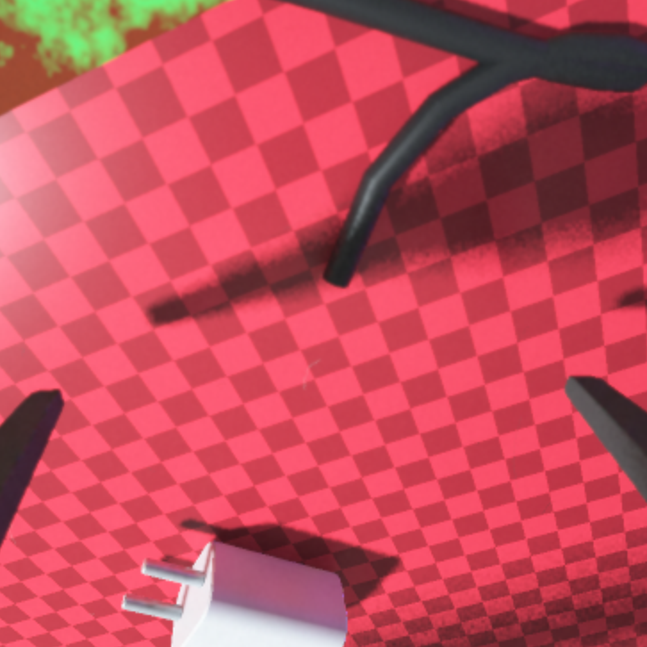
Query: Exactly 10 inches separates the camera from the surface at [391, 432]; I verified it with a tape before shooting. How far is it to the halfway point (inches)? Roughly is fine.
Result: 5 inches
